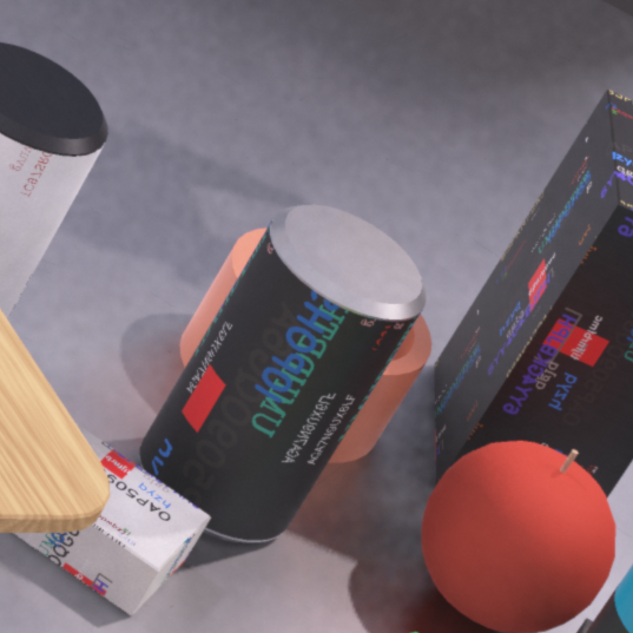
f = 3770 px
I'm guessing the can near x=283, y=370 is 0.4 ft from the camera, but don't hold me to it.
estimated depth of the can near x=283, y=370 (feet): 4.6
